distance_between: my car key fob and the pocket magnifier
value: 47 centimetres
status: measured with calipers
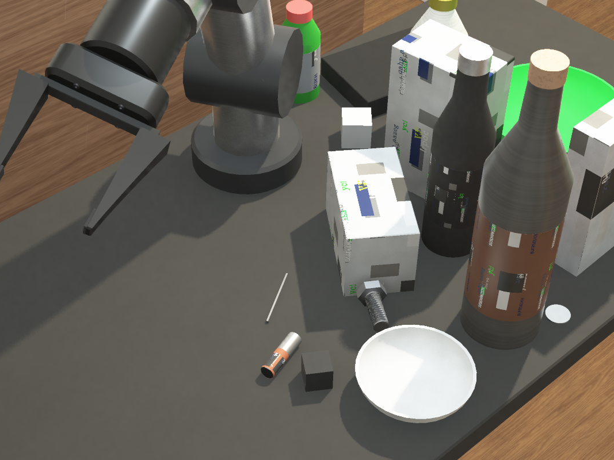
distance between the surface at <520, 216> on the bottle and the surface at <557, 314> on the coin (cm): 18
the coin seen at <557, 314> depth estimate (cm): 109
